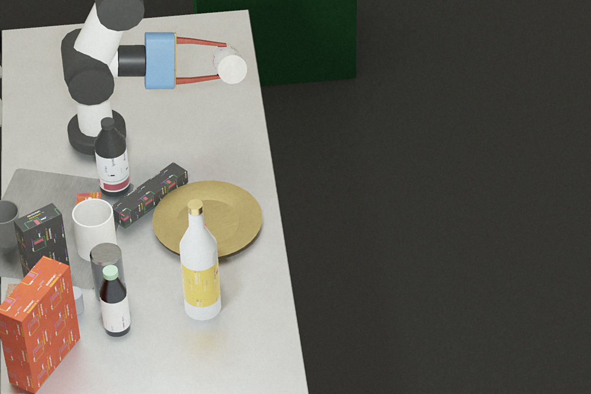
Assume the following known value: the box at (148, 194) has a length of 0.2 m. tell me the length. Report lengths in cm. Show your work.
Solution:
True size = 20.0 cm (from the question)
There's nothing to calculate: the length is 20.0 cm.
